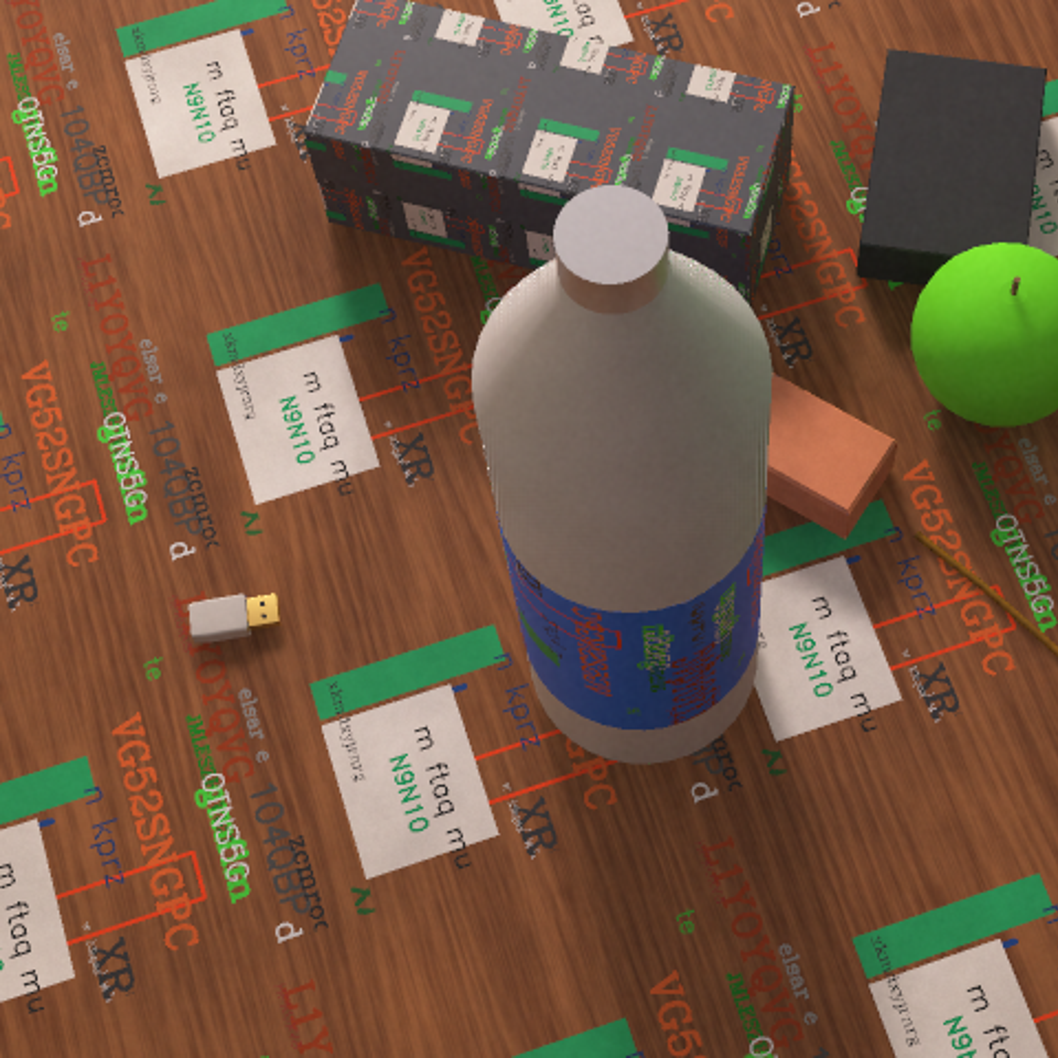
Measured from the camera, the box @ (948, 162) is 36.6 in away.
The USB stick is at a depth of 34.2 in.
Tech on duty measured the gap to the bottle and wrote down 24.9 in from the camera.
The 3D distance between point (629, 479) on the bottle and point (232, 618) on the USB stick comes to 11.4 in.
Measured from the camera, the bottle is 24.9 in away.
